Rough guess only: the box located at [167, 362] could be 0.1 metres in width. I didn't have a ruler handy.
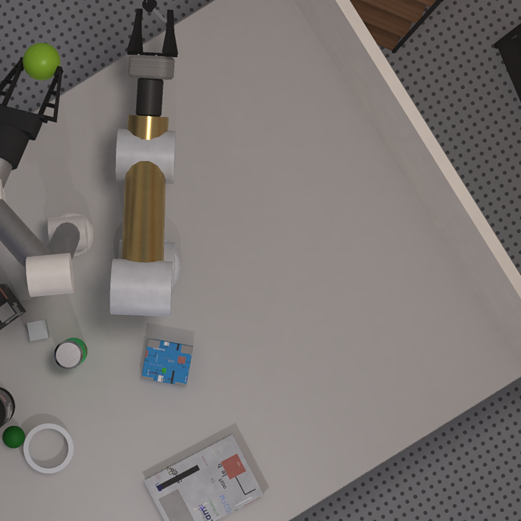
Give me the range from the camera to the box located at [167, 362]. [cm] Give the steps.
Real span ≈ 8.4 cm
Edge pixels: (145, 358), (189, 366)
Span in the image = √((189 − 145)² + (366 − 358)²) = 45 px
Focal length ≈ 1560 px
Depth = focal length × real span / span in the image = 1560 × 8.4 / 45 = 291.2 cm
